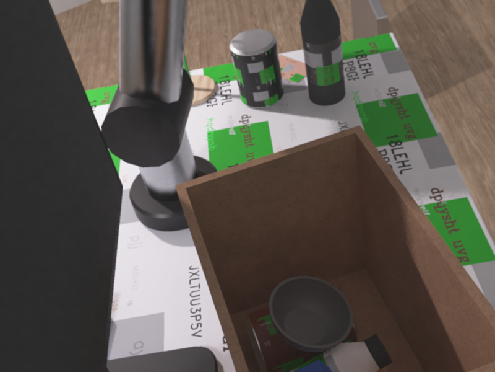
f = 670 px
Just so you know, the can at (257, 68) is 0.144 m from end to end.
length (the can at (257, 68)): 0.144 m
